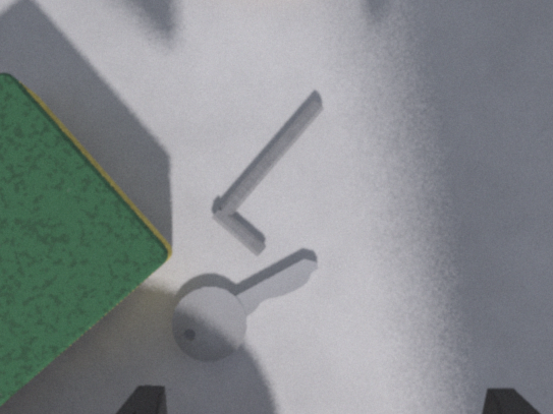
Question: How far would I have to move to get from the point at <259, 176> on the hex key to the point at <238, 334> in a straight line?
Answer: 54 millimeters

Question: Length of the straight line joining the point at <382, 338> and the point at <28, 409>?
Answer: Around 122 millimeters, point to point.

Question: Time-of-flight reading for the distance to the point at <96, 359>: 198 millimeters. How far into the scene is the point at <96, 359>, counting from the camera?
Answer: That's given as 198 millimeters.

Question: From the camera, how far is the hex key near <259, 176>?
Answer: 202 millimeters.

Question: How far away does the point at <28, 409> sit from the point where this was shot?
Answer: The depth is 195 millimeters.

